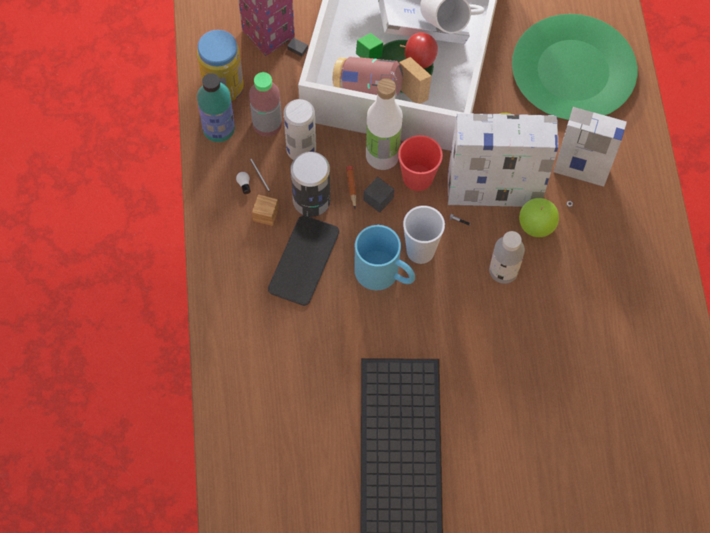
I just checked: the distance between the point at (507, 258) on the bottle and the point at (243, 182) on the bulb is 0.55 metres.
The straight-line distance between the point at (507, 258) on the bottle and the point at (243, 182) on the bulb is 0.55 metres.
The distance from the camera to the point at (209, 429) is 2.46 metres.
